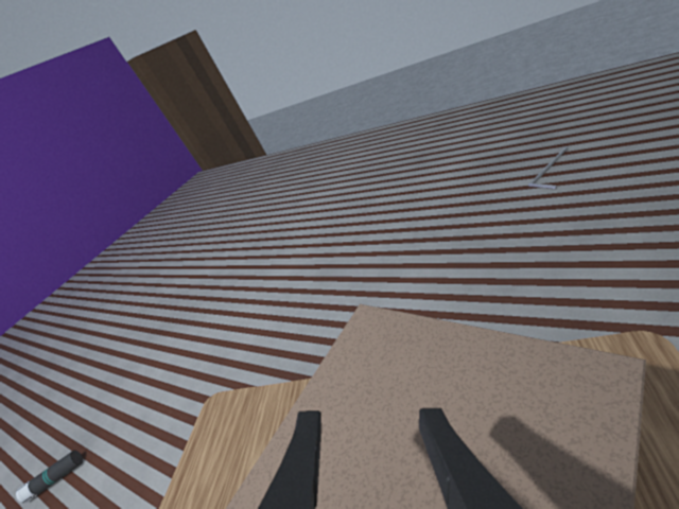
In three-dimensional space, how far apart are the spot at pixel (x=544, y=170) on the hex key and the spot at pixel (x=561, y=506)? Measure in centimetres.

33.5 cm.

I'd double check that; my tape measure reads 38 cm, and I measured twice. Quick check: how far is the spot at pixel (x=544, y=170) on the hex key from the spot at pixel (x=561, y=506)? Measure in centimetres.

38 cm.

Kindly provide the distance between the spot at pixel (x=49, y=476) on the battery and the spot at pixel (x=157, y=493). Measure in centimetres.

14.1 cm.

